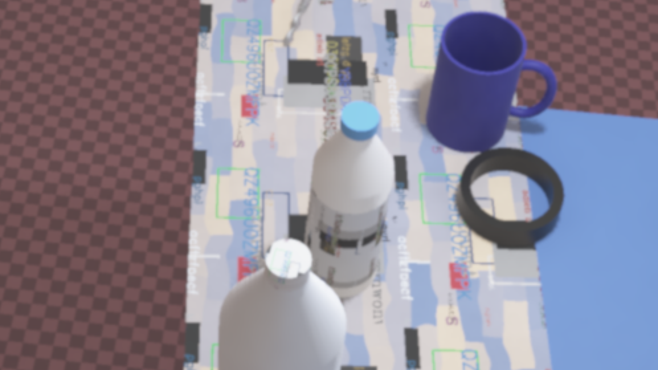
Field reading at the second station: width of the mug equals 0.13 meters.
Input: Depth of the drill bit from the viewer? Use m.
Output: Roughly 1.73 meters
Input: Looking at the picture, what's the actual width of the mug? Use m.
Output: 0.13 meters
